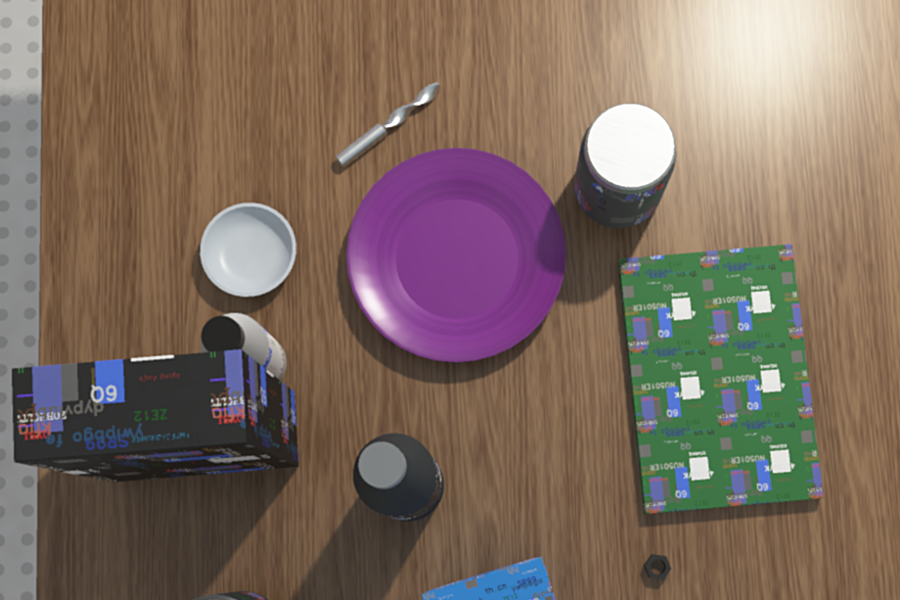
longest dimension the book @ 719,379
215 millimeters
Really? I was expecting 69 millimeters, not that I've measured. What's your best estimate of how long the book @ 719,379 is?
215 millimeters
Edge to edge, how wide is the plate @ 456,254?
183 millimeters
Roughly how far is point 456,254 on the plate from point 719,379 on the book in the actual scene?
246 millimeters
